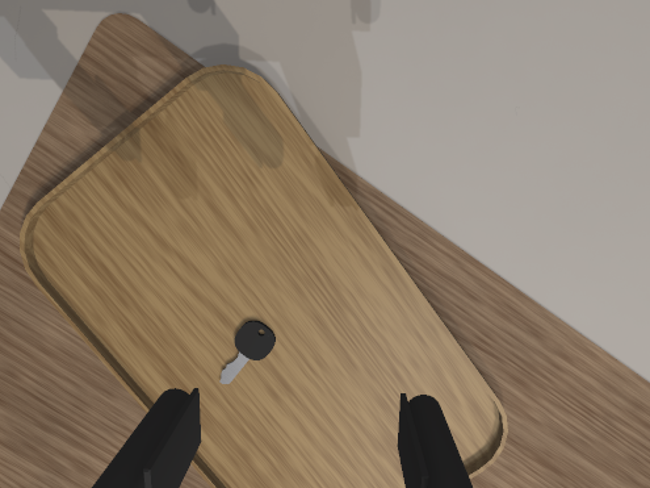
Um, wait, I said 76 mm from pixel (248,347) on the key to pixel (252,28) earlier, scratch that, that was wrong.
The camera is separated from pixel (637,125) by 258 mm.
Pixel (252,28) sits 264 mm from the camera.
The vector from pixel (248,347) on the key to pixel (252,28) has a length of 180 mm.
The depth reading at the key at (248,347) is 287 mm.
